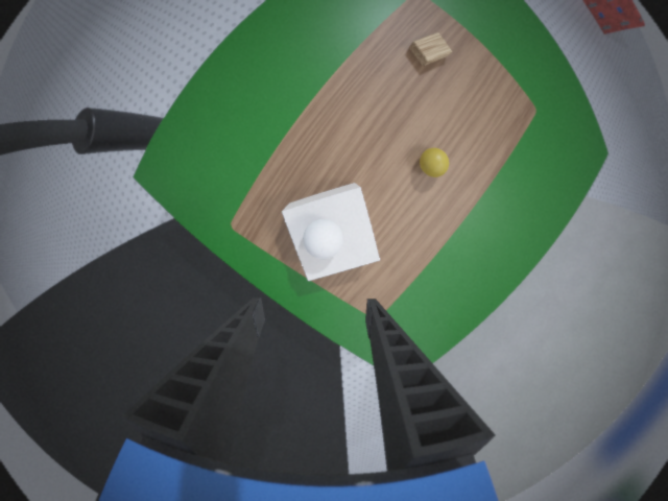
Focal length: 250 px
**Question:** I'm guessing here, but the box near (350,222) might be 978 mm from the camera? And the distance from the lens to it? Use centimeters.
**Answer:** Roughly 27.7 centimeters.

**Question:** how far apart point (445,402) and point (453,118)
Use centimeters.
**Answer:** approx 35.2 centimeters

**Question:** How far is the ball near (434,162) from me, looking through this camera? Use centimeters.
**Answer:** It's about 27.2 centimeters away.

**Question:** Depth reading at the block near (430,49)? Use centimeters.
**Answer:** It's 23 centimeters away.

